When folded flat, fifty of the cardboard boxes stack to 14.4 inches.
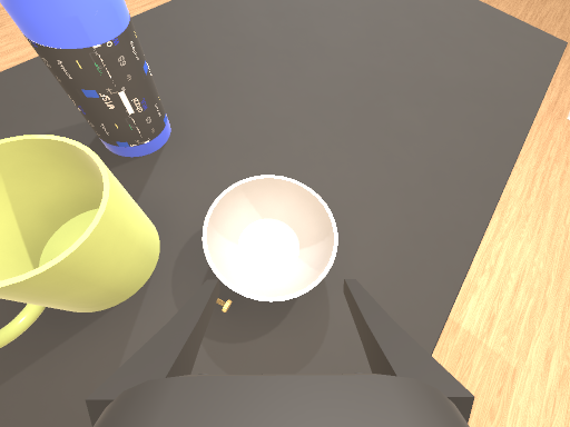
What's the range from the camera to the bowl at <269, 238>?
9.3 inches
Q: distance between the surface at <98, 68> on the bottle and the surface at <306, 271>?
8.3 inches
